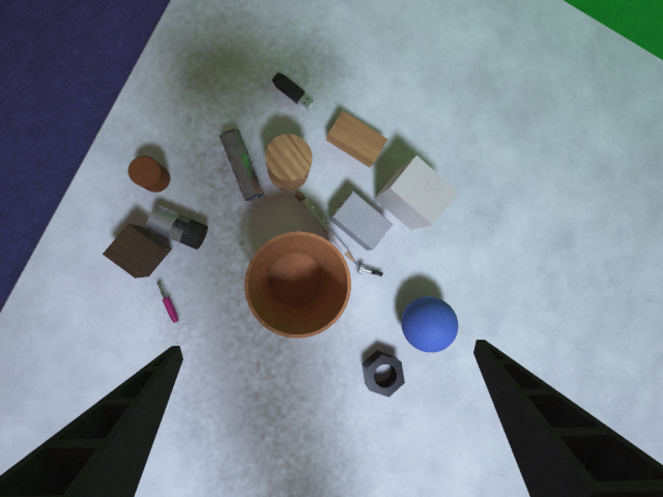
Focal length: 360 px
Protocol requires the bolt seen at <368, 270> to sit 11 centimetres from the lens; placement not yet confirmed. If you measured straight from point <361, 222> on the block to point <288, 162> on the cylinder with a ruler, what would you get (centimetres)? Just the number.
9.2

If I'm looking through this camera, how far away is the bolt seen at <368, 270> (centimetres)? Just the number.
38.4

